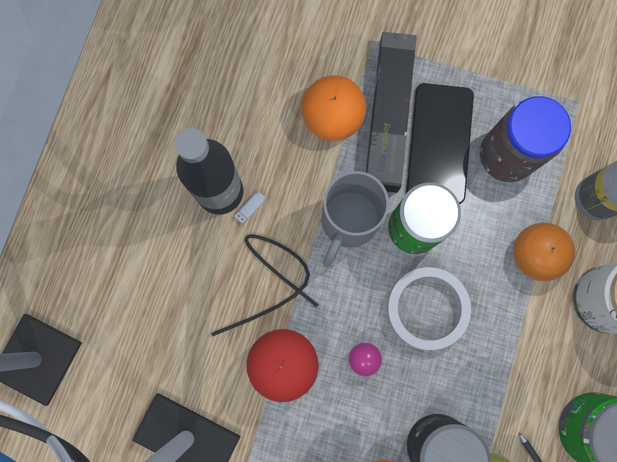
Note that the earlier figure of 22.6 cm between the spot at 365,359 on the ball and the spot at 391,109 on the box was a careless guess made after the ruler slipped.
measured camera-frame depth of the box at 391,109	88.9 cm
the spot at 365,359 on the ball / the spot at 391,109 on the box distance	30.2 cm
